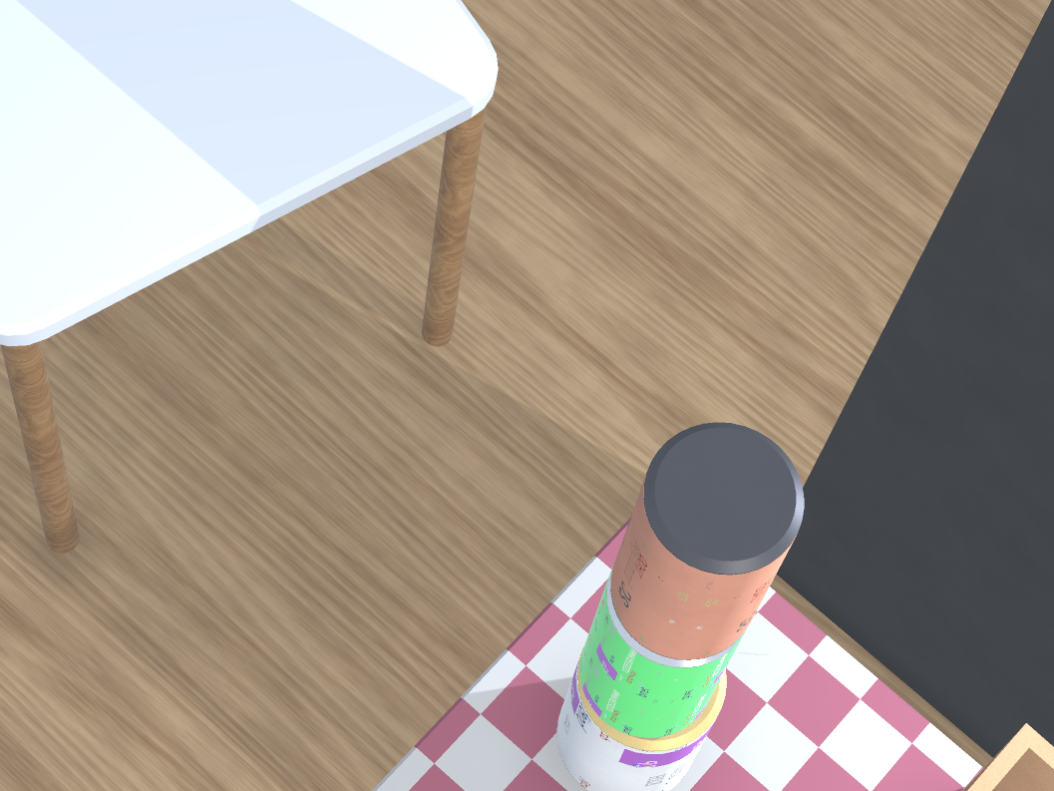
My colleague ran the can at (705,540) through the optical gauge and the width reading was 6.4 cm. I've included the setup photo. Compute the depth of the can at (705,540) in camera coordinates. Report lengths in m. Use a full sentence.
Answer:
Measured from the camera, the can at (705,540) is 1.041 meters away.
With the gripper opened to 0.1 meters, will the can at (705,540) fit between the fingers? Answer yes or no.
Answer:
yes
